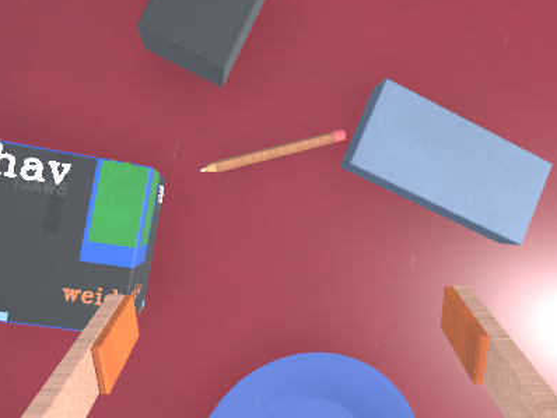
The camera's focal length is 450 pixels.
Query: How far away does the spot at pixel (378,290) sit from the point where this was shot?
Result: Measured from the camera, the spot at pixel (378,290) is 30.6 cm away.
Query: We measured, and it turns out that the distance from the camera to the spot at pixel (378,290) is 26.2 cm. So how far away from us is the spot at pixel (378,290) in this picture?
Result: The scene depth at the spot at pixel (378,290) is 26.2 cm.
